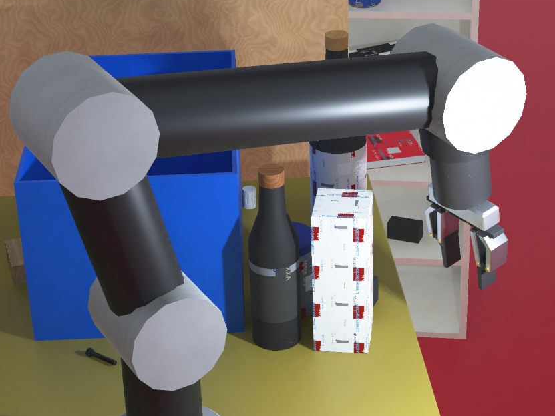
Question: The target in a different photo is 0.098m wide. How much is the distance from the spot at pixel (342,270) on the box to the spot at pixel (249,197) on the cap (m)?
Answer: roughly 0.4m

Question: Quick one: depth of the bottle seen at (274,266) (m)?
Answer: roughly 1.66m

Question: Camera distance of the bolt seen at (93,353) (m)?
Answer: roughly 1.71m

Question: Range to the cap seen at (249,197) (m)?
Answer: roughly 2.03m

